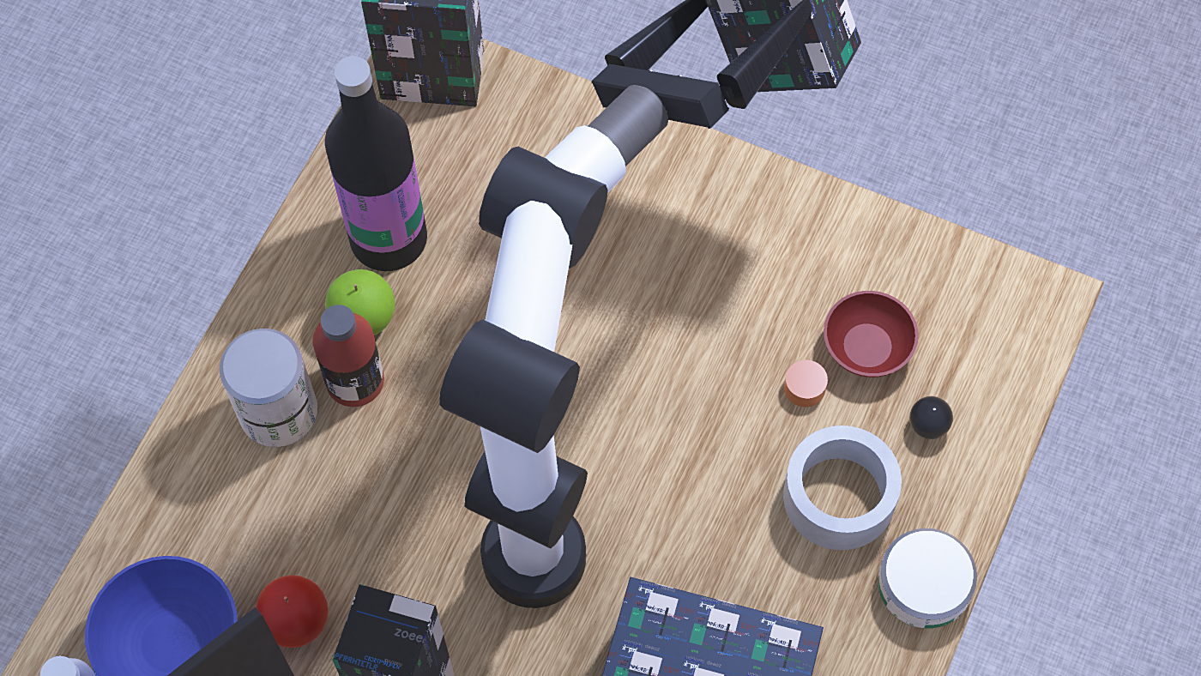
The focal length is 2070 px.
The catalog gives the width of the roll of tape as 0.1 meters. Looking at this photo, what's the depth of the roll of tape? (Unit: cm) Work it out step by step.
Real size = 10.0 cm (as stated)
Endpoints: (787, 474), (897, 501)
Size in pixels = √((897 - 787)² + (501 - 474)²) = 113 px
Distance = focal length × real size / size in pixels = 2070 × 10.0 / 113 = 183.2 cm
